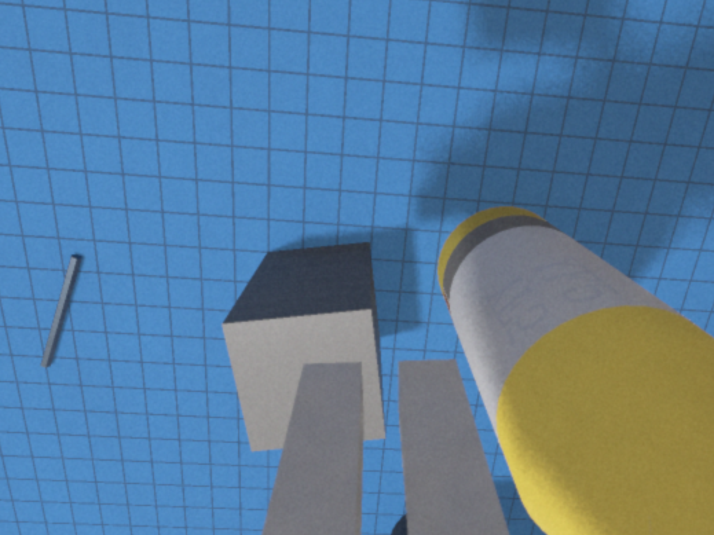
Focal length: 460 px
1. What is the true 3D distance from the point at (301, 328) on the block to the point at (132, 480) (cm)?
16.5 cm.
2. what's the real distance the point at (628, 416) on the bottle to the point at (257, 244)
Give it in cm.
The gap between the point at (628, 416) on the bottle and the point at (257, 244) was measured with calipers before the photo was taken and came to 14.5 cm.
14.5 cm.
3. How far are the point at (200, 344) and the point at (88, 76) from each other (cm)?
11.1 cm.
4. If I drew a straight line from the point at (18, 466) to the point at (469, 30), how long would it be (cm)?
27.6 cm.
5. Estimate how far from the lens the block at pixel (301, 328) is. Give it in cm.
13 cm.
